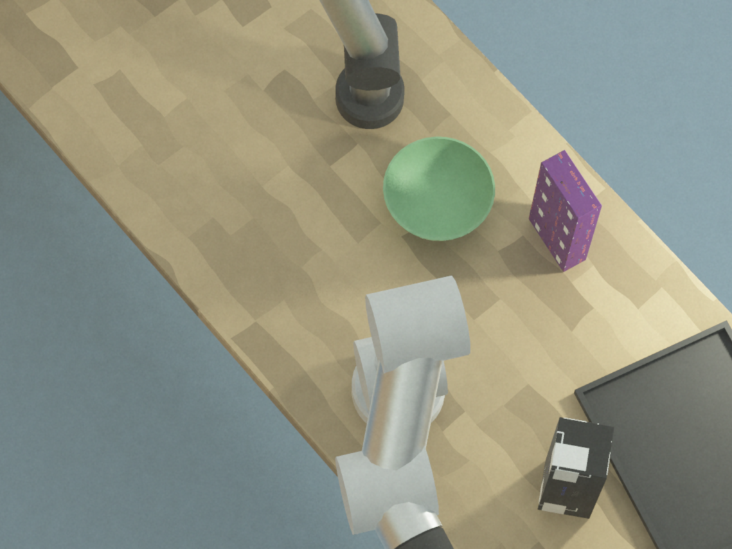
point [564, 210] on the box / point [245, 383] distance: 1 m.
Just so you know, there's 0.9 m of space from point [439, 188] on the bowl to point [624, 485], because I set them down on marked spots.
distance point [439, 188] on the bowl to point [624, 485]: 0.9 m.
